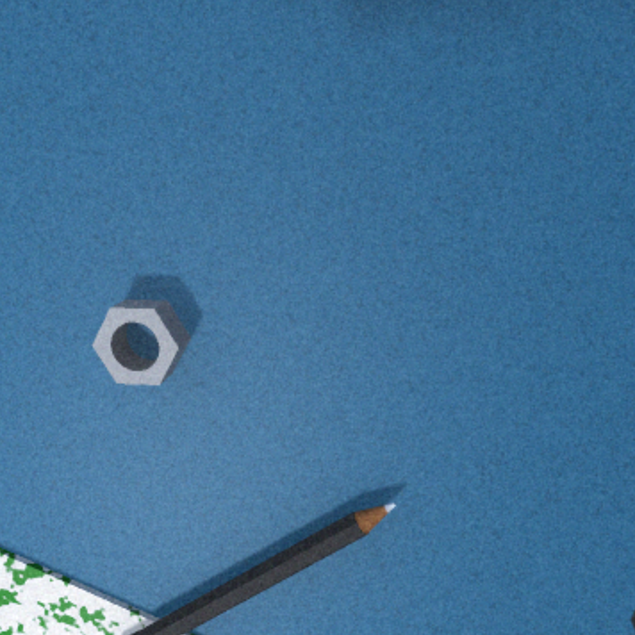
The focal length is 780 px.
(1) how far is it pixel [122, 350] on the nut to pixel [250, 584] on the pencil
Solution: 7 cm
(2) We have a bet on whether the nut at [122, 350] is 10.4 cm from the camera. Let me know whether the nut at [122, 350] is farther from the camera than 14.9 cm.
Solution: yes
